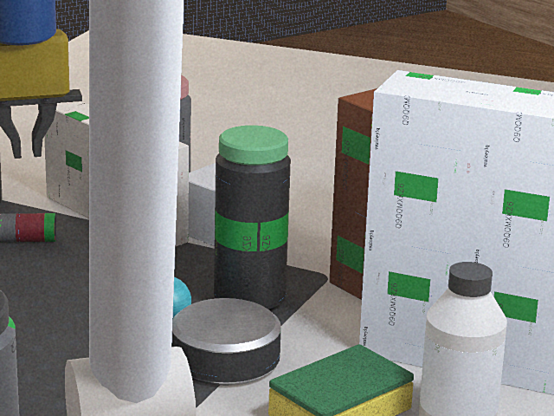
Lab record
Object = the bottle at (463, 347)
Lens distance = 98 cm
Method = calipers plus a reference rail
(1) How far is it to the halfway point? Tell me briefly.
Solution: It works out to 49 cm.
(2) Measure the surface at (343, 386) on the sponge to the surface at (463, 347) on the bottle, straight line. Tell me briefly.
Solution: It comes to 9.4 cm.
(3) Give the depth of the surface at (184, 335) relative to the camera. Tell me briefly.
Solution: The depth is 107 cm.
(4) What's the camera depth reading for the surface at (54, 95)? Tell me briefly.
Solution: 116.4 cm.
